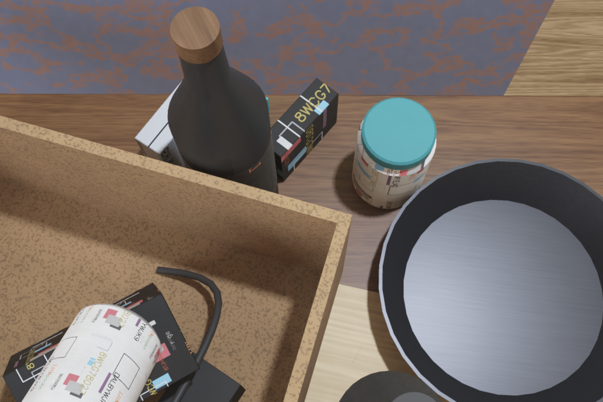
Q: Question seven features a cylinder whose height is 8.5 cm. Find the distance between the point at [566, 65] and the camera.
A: 156.4 cm
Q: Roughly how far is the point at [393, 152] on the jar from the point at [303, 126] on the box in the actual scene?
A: 10.2 cm
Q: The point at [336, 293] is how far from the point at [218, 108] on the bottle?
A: 25.8 cm
